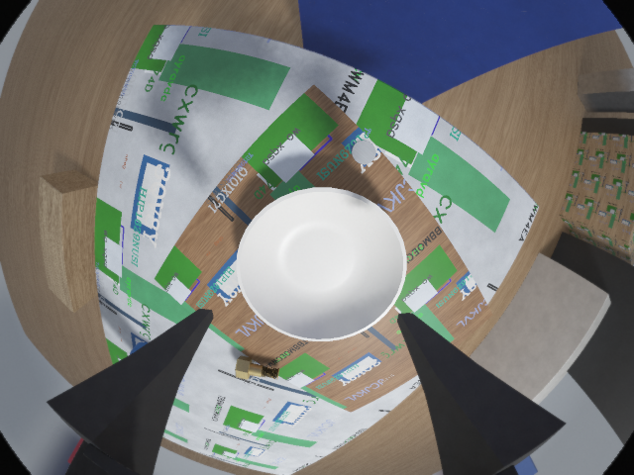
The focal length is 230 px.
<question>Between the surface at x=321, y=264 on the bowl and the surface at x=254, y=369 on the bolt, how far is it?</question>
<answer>15.4 cm</answer>
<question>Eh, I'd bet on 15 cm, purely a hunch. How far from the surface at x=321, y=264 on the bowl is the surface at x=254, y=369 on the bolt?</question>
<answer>15.4 cm</answer>
